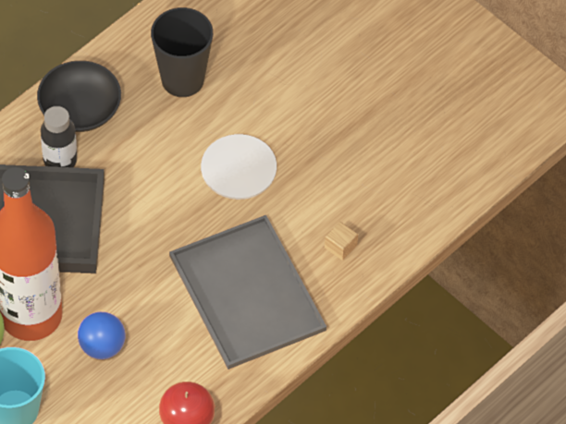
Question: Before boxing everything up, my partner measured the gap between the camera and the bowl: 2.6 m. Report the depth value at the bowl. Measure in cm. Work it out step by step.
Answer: Depth ≈ 260.0 cm (from the question)
Answer: 260.0 cm
